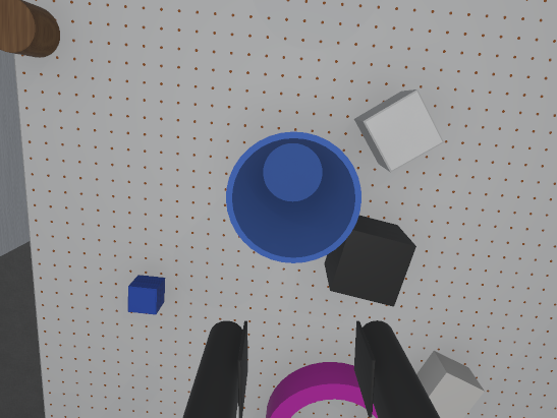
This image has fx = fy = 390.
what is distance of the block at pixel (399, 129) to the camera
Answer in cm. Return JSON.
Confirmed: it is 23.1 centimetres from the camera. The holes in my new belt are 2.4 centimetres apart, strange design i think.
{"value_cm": 23.1}
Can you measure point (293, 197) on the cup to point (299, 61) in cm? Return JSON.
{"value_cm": 9.4}
